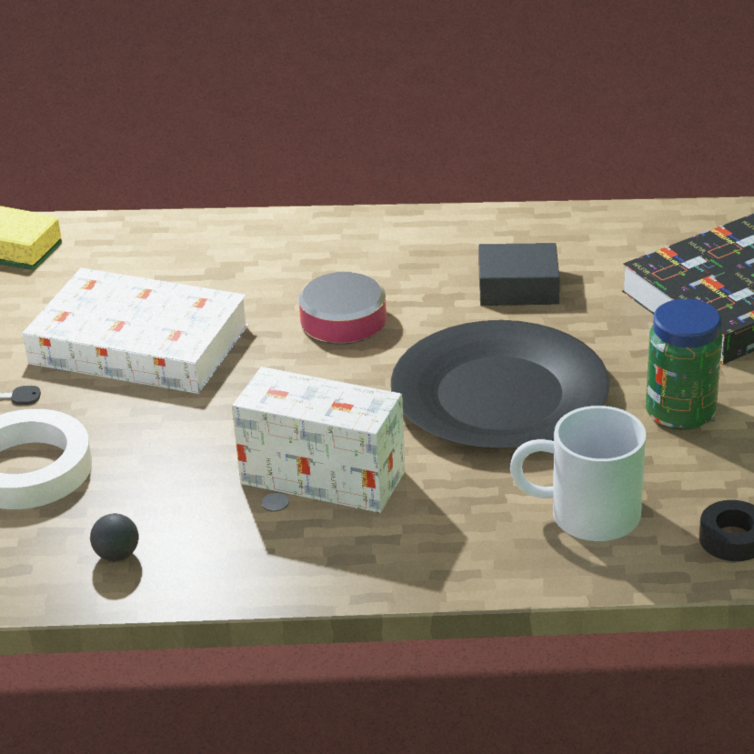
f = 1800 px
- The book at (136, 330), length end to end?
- approx. 19cm
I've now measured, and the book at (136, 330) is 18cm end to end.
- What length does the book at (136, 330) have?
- 18cm
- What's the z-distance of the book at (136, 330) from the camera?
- approx. 165cm
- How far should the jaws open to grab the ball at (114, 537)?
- approx. 4cm
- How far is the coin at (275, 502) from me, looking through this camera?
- approx. 151cm
